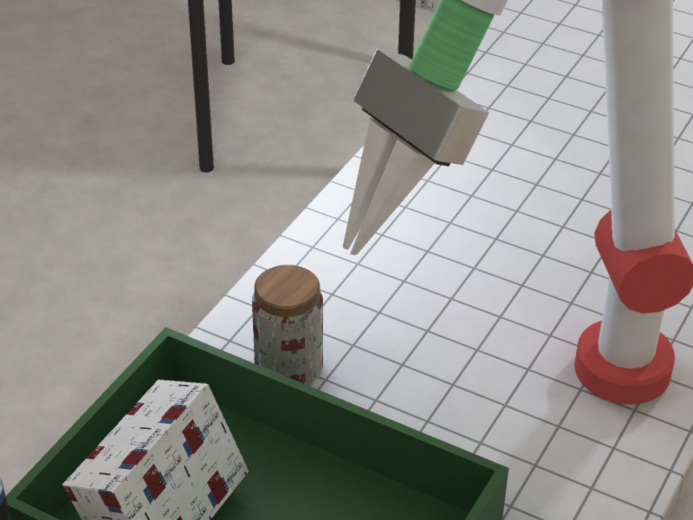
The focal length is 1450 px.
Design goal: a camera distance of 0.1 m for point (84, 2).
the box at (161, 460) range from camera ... 1.3 m
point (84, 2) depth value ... 3.3 m
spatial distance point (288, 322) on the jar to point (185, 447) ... 0.2 m
